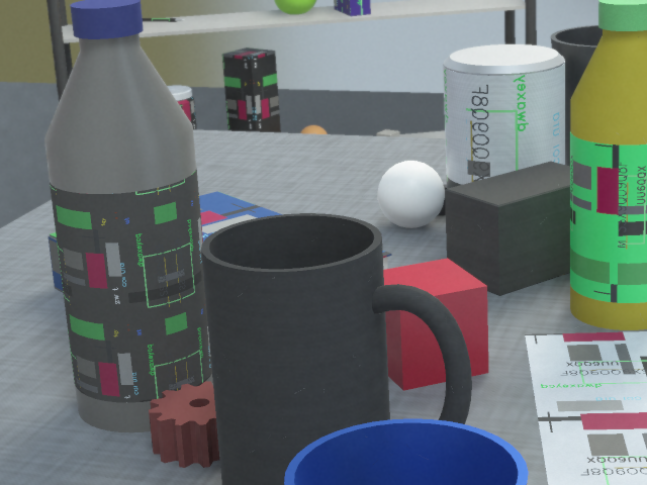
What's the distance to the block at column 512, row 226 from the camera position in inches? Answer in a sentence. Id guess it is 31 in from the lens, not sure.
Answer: The camera is separated from the block at column 512, row 226 by 29.8 in.
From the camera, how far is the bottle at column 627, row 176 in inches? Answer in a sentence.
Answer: The distance between the lens and the bottle at column 627, row 176 is 26.9 in.
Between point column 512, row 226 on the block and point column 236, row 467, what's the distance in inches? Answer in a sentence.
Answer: The straight-line distance between point column 512, row 226 on the block and point column 236, row 467 is 10.8 in.
